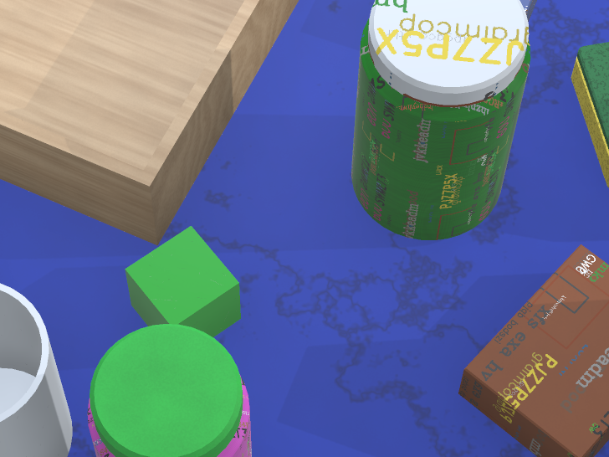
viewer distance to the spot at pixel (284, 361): 819 millimetres.
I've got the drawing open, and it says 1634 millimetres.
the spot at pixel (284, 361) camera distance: 1634 millimetres.
